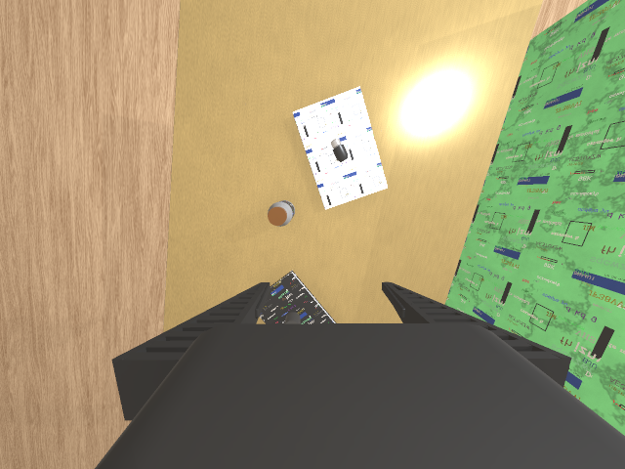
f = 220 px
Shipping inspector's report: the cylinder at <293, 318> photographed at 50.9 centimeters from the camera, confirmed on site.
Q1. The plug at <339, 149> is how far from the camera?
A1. 43 centimeters

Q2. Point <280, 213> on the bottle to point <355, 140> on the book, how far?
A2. 22.5 centimeters

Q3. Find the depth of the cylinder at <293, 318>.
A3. 50.9 centimeters

